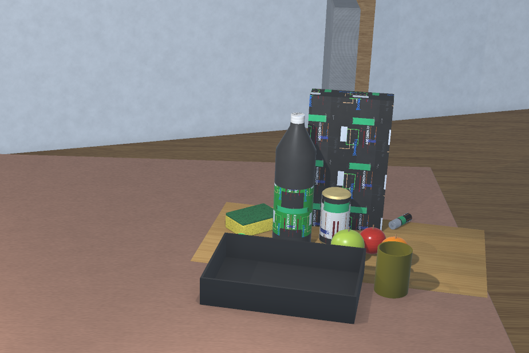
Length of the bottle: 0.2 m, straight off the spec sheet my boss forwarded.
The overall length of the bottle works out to 0.2 m.
